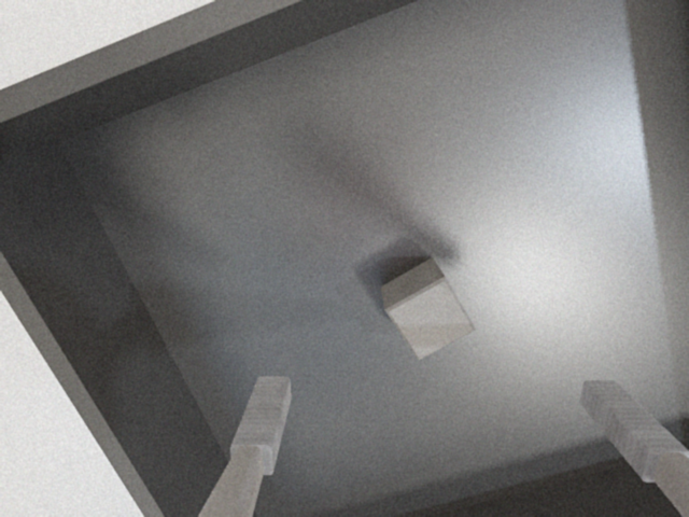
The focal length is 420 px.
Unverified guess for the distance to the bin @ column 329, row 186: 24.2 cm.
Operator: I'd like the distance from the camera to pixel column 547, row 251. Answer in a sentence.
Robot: The camera sees pixel column 547, row 251 at a depth of 18.2 cm.
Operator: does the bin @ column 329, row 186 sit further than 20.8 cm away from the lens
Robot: Nope.
